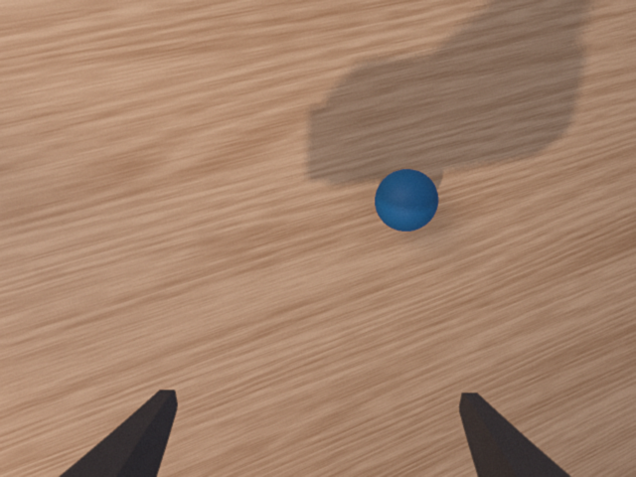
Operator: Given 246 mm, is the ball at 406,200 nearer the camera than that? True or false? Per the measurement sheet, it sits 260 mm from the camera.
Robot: False
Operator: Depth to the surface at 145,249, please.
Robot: About 261 mm
